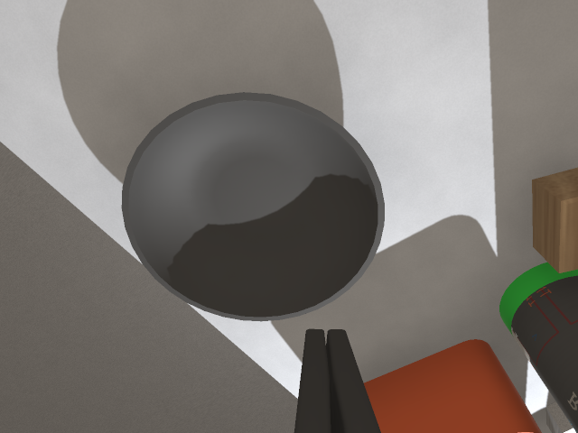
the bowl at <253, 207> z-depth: 0.2 metres.
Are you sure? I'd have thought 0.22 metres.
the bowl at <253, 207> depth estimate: 0.2 metres.
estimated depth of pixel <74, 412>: 1.65 metres.
